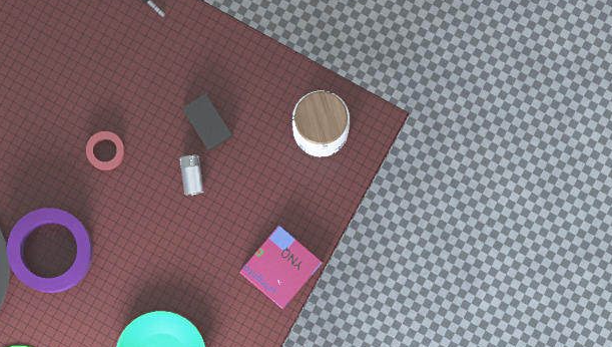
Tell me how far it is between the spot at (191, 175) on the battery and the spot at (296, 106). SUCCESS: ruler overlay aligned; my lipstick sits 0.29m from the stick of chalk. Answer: 0.2m.
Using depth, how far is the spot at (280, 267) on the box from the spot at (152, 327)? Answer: 0.19m.
